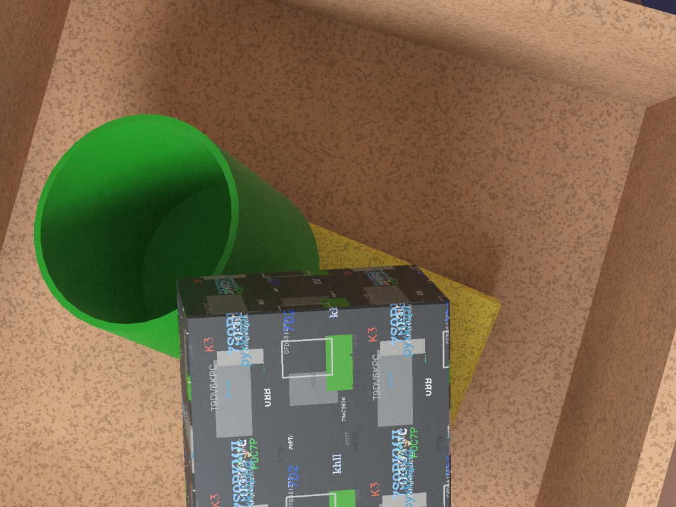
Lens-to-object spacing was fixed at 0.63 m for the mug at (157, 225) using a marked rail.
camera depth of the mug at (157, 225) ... 0.63 m
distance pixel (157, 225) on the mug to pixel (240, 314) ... 0.17 m
